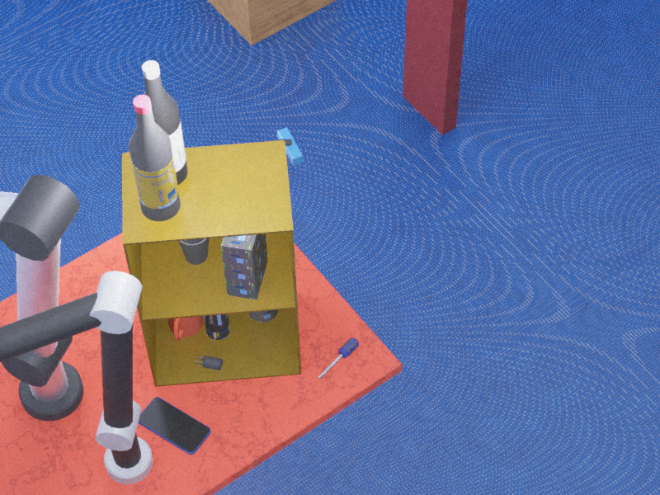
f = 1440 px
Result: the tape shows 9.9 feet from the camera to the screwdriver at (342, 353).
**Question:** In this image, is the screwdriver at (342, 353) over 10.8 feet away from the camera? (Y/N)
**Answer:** N.

